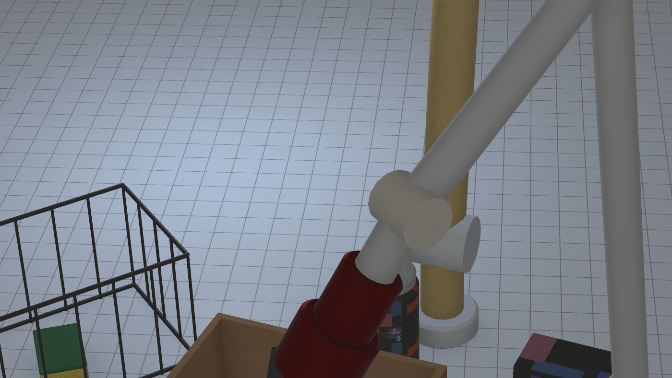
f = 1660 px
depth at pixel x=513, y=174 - 8.3 feet
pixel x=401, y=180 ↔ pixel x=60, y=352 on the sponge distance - 2.6 feet
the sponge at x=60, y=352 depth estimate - 7 feet
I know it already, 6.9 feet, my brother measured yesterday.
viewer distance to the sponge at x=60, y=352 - 6.9 feet
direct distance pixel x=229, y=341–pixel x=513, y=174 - 2.1 feet
